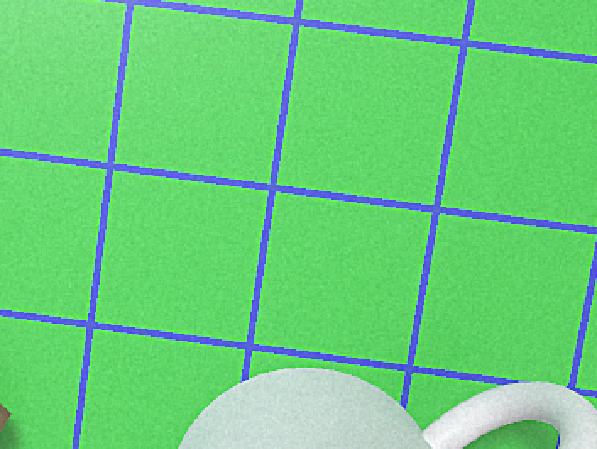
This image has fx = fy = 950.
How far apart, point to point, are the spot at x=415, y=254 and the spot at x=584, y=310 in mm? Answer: 52 mm
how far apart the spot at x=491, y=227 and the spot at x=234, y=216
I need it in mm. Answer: 75 mm
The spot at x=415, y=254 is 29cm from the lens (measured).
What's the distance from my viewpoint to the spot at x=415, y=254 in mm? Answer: 290 mm
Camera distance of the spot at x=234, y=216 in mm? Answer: 283 mm
